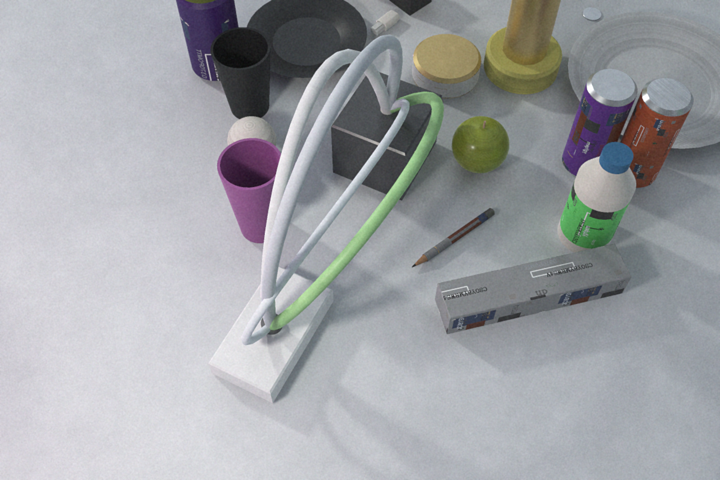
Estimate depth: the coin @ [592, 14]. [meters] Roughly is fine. 1.11
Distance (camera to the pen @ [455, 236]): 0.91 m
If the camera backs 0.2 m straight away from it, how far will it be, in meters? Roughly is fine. 1.11
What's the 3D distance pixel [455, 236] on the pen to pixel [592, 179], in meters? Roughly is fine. 0.16
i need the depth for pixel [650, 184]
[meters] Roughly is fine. 0.95
